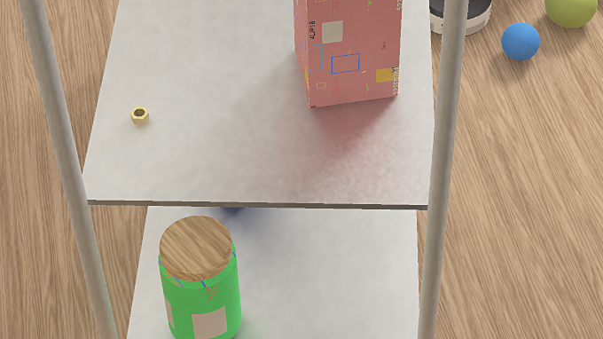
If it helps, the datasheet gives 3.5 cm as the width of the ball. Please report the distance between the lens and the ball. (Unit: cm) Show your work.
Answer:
Actual size = 3.5 cm (as stated)
Edges: (507, 55), (534, 28)
Size in pixels = sqrt((534 - 507)^2 + (55 - 28)^2) = 38 px
Focal length: about 1260 px
Distance = focal length * actual size / size in pixels = 1260 * 3.5 / 38 = 116.1 cm
